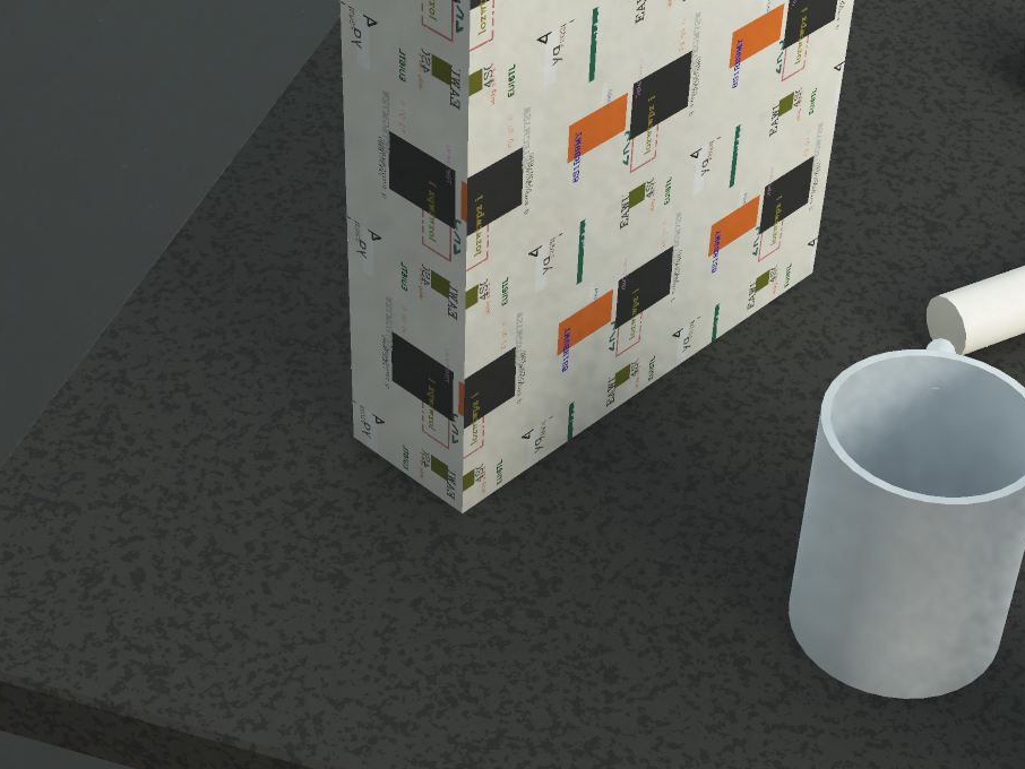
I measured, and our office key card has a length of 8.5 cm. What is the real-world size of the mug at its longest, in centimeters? Probably 11.4 centimeters.
